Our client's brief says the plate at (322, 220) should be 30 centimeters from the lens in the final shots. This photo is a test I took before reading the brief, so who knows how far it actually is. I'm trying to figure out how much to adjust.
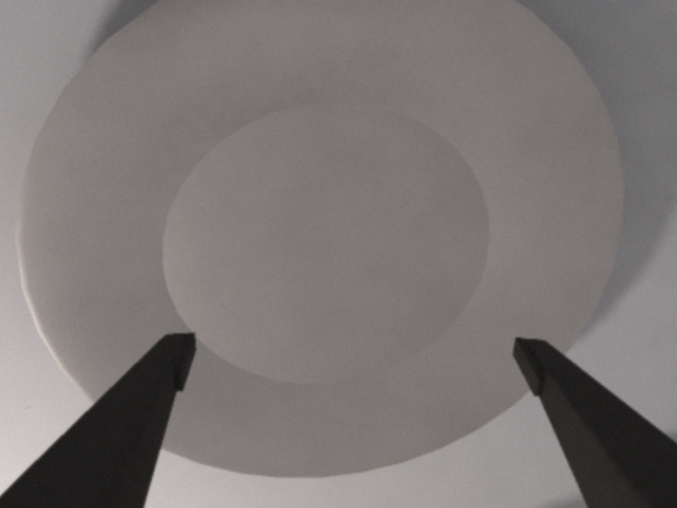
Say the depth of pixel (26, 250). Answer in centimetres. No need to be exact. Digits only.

24

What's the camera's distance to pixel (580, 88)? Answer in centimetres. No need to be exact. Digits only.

23

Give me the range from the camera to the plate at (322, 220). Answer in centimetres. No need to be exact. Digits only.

26

